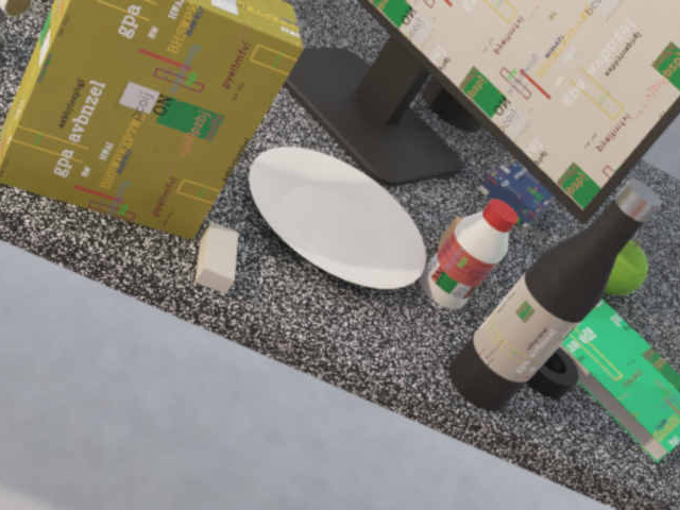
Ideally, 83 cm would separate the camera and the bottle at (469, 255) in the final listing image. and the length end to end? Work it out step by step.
Depth ≈ 96.0 cm
Edges: (434, 299), (508, 205)
Size in the image = sqrt((508 - 434)^2 + (299 - 205)^2) = 120 px
Focal length ≈ 1050 px
Real size = depth * size in the image / focal length = 96.0 * 120 / 1050 = 11.0 cm
